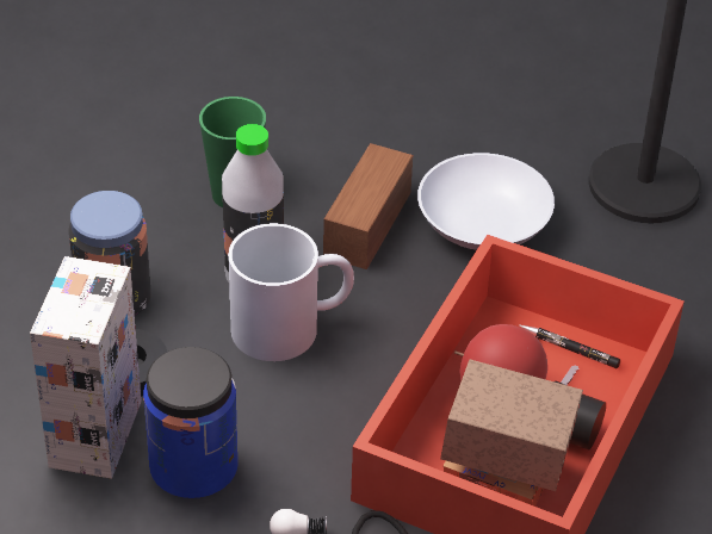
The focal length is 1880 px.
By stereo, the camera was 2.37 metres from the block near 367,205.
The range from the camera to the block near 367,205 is 2.37 metres.
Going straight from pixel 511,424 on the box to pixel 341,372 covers 0.29 metres.
